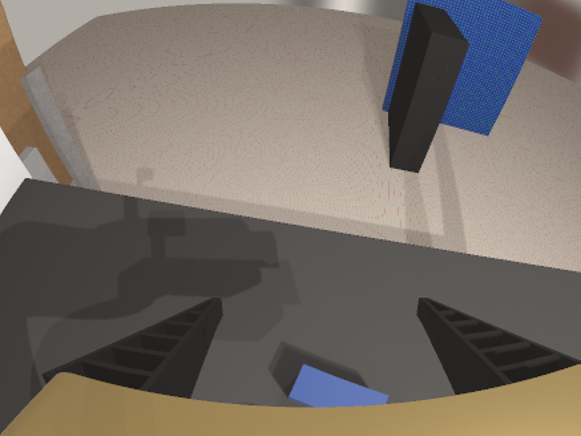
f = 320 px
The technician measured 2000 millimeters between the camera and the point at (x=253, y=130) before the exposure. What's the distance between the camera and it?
It's 2000 millimeters, as stated.
